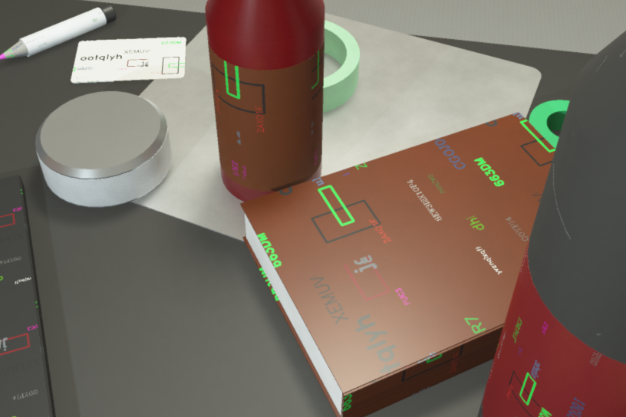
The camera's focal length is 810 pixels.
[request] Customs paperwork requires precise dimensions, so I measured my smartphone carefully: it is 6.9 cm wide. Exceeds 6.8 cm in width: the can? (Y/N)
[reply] Y
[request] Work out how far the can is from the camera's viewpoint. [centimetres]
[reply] About 51.8 cm
